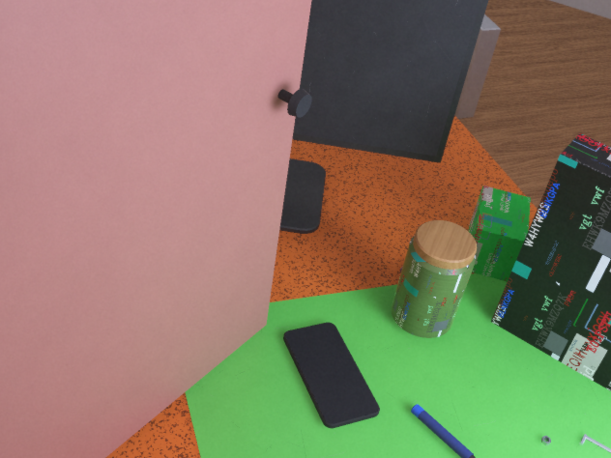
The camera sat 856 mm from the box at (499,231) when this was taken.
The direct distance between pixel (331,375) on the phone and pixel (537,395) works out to 203 mm.
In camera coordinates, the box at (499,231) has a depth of 856 mm.
